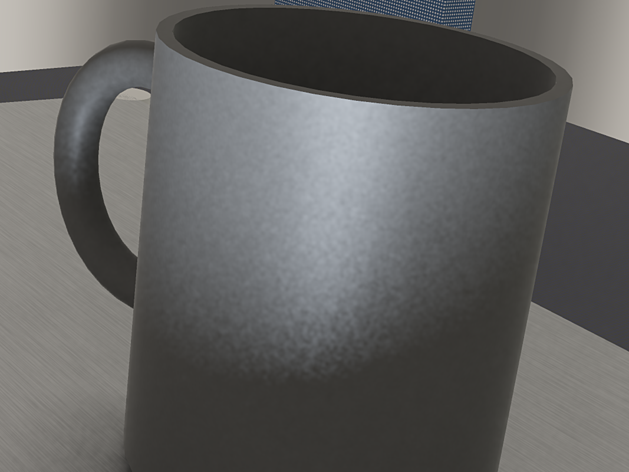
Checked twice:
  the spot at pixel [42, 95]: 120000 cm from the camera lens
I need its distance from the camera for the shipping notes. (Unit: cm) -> It looks closer to 531.4 cm, so I'd double-check that 120000 cm.
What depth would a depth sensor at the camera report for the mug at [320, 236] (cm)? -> 21.6 cm
